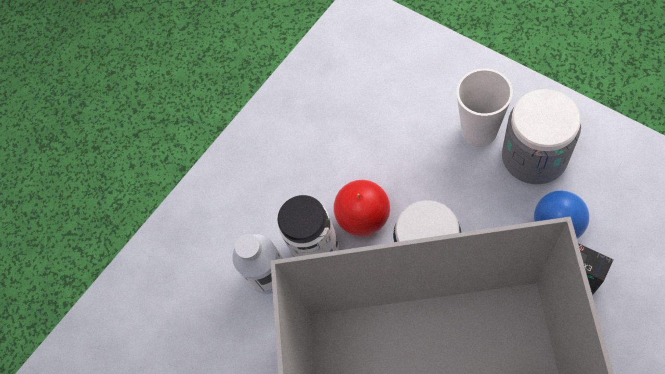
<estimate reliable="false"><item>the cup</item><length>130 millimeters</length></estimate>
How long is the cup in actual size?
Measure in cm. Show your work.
Distance ~ 91.0 cm
Endpoints: (465, 140), (493, 69)
Size in pixels = sqrt((493 - 465)**2 + (140 - 69)**2) = 76 px
Focal length ~ 680 px
True size = distance * size in pixels / focal length = 91.0 * 76 / 680 = 10.2 cm
